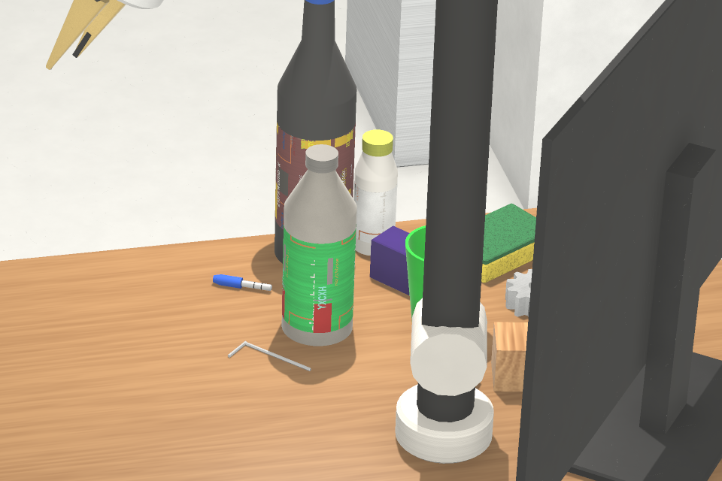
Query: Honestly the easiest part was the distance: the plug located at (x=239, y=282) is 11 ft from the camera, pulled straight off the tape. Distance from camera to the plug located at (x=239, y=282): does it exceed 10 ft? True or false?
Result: True
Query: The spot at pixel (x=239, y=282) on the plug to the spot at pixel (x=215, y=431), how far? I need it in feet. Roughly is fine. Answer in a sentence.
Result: The direct distance between the spot at pixel (x=239, y=282) on the plug and the spot at pixel (x=215, y=431) works out to 1 ft.
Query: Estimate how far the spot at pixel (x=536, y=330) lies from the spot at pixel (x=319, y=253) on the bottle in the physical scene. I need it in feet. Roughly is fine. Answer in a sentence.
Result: Measured in 3D, the distance from the spot at pixel (x=319, y=253) on the bottle to the spot at pixel (x=536, y=330) is 2 ft.
